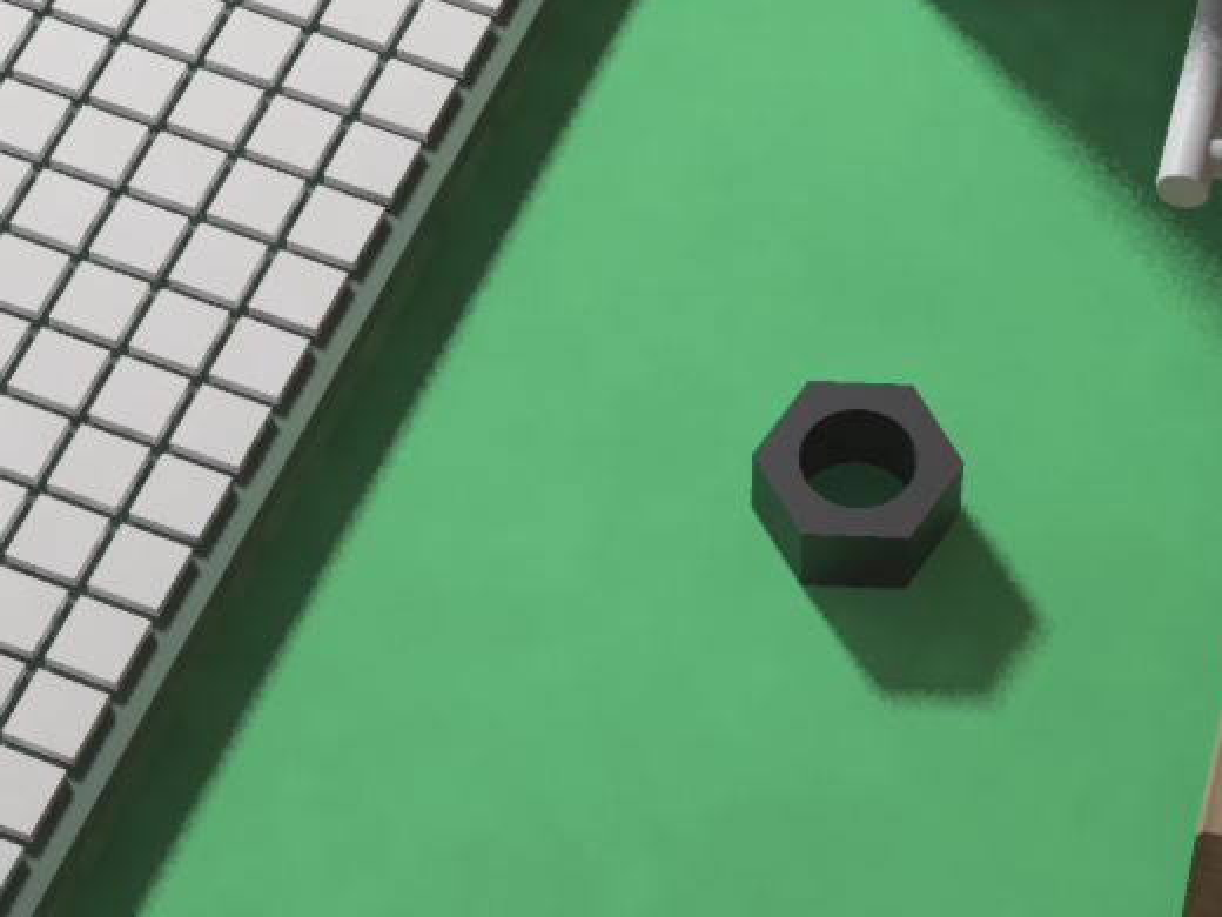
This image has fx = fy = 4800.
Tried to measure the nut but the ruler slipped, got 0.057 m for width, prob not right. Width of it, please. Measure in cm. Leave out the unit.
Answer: 4.3
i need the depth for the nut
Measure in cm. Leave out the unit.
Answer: 101.9
